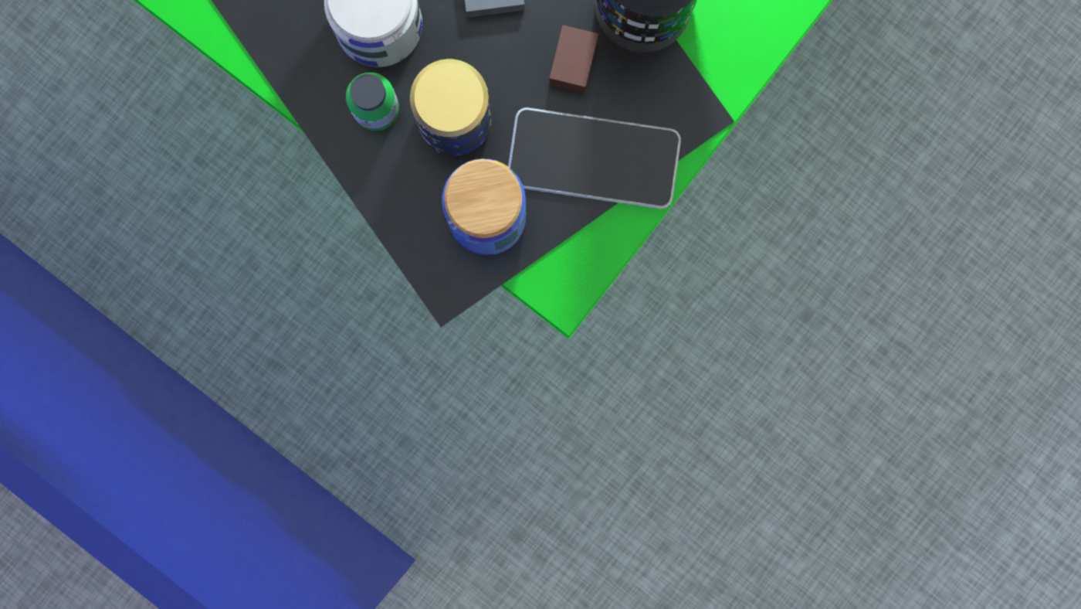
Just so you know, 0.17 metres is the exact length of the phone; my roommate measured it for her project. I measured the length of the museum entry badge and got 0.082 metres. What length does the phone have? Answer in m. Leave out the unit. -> 0.17
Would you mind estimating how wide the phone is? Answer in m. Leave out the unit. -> 0.08
